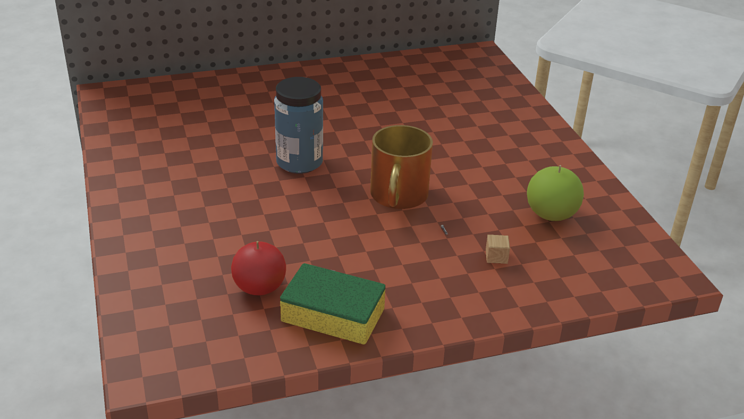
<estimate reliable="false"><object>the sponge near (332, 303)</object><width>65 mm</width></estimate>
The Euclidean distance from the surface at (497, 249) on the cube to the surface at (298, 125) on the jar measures 316 mm.
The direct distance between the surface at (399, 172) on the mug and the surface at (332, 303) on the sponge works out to 233 mm.
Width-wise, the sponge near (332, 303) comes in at 73 mm.
